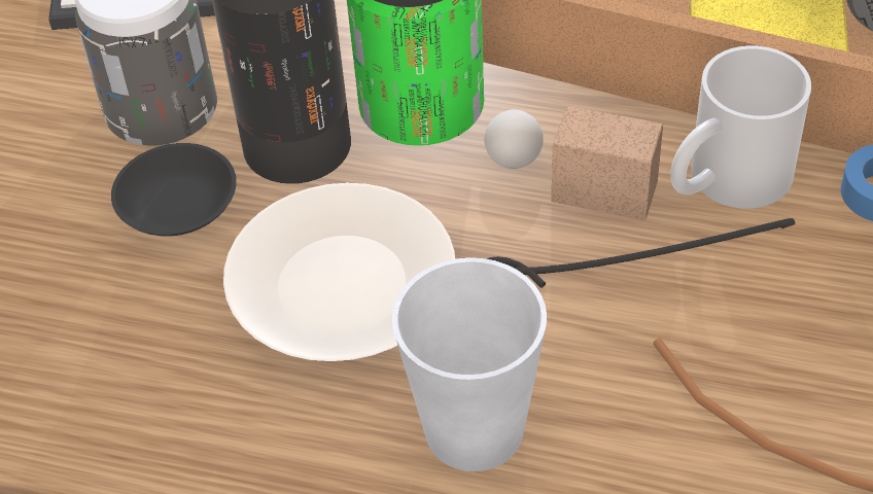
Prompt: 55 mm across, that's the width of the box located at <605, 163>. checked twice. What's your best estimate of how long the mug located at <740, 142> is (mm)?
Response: 82 mm

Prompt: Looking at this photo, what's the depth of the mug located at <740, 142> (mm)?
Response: 733 mm

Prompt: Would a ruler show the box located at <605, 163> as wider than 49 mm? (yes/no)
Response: Yes

